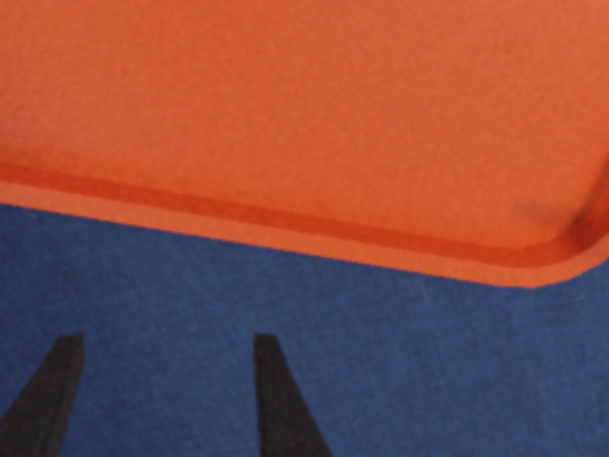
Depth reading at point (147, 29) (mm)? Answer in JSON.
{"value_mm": 204}
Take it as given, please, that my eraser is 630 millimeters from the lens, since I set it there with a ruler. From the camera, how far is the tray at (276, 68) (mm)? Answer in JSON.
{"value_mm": 215}
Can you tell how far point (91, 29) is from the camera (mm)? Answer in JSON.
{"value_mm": 202}
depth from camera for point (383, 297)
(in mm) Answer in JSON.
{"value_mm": 265}
